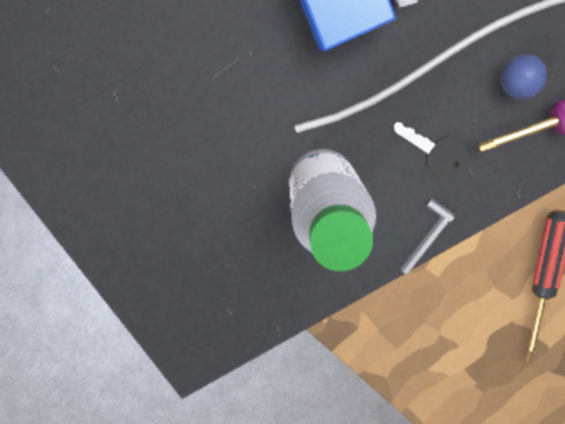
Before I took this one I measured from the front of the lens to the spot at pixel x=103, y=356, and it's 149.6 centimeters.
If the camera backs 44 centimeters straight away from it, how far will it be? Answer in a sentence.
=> That would be 193.6 centimeters.
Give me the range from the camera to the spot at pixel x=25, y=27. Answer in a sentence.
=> The depth is 38.7 centimeters.
